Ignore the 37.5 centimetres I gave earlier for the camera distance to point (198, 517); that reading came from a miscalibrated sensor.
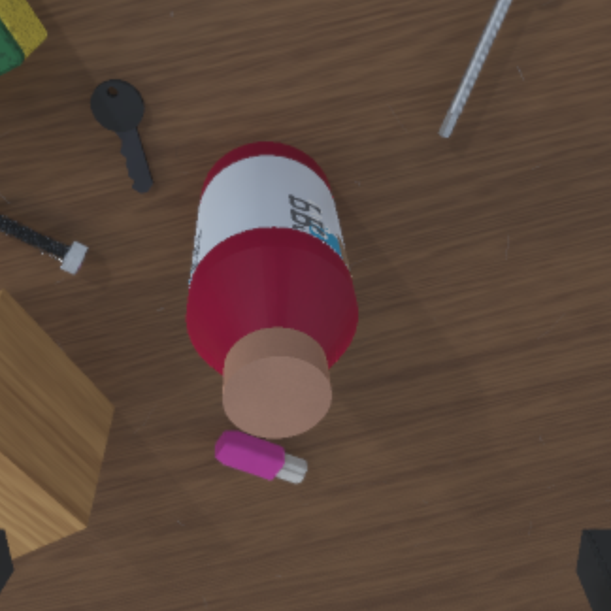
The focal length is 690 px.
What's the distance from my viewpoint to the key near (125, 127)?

26.7 centimetres

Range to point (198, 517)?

40 centimetres

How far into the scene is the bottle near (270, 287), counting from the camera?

20.2 centimetres

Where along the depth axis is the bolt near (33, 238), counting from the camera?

28.5 centimetres

